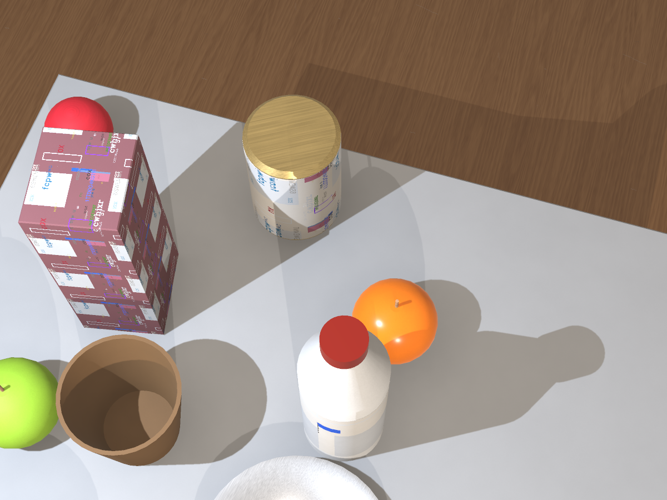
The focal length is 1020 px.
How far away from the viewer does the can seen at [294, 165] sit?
Somewhere near 747 millimetres.
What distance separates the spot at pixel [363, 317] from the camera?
759 millimetres, roughly.
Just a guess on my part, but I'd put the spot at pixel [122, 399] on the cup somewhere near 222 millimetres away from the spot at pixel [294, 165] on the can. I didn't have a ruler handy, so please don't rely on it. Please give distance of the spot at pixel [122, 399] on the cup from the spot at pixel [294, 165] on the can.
I'd say 224 millimetres.
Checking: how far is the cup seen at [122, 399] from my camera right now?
It's about 782 millimetres away.
